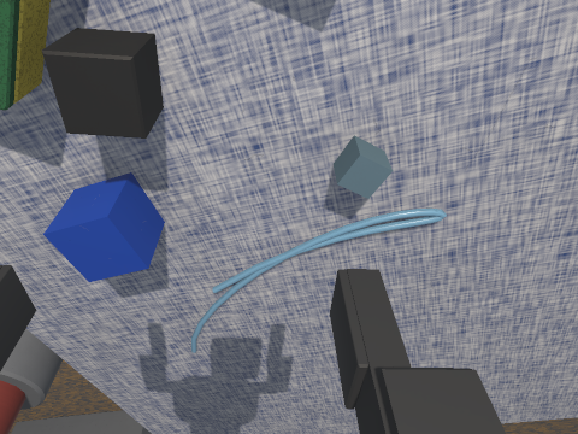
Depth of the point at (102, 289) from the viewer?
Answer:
298 millimetres.
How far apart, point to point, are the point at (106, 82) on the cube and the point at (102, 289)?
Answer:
199 millimetres.
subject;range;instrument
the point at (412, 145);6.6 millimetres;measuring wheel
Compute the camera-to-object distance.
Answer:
About 220 millimetres, going by the photo. Is 6.6 millimetres a typo?
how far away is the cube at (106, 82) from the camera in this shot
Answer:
155 millimetres.
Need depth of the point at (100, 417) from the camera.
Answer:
2079 millimetres.
